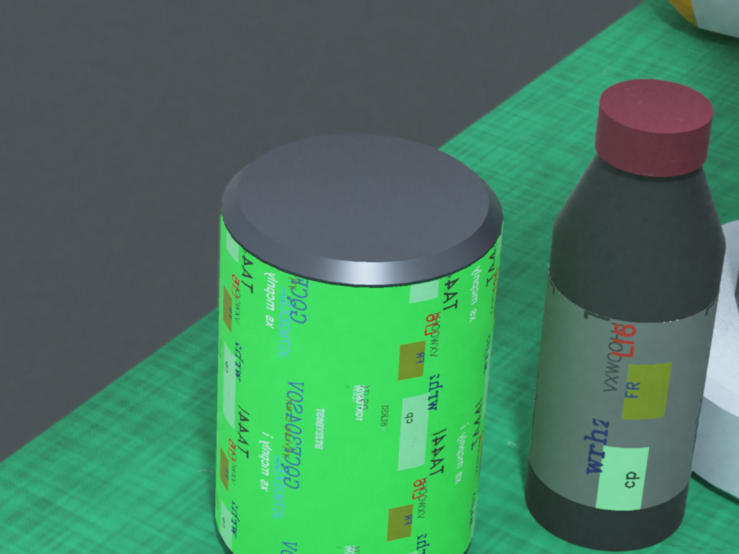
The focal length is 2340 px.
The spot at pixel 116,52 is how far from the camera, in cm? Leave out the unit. 268
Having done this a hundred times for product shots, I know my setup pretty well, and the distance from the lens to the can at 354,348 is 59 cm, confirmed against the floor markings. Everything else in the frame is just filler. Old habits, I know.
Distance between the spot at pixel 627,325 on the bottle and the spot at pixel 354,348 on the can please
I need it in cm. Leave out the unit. 8
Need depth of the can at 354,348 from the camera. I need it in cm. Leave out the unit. 59
